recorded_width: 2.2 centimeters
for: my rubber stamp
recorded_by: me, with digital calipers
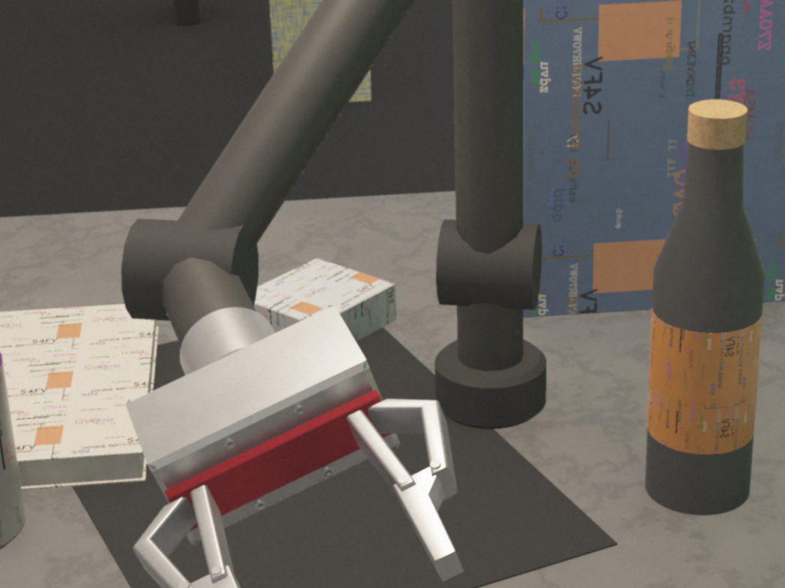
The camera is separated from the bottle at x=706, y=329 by 90.3 centimeters.
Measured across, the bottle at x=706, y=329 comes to 5.9 centimeters.
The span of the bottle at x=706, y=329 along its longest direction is 23.5 centimeters.
